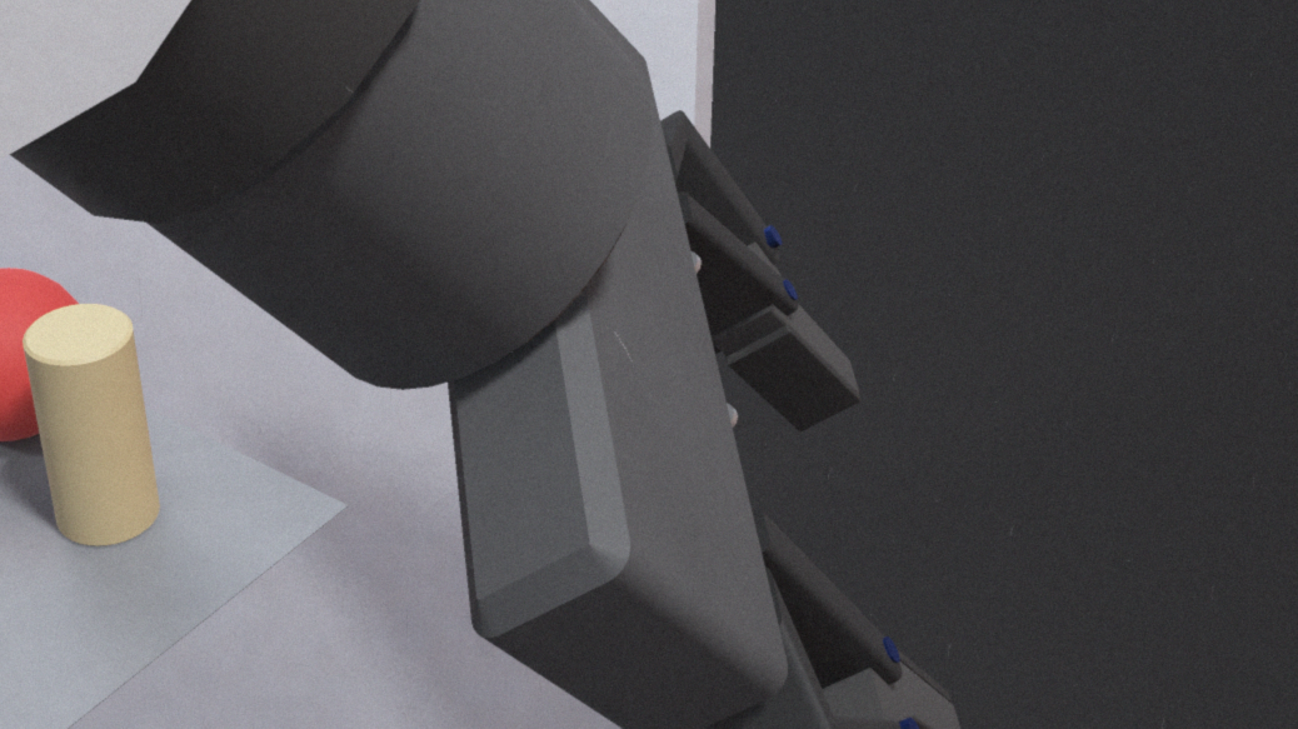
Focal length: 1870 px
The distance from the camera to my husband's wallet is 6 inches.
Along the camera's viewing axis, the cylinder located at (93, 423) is 23 inches out.
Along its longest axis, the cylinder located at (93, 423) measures 3 inches.
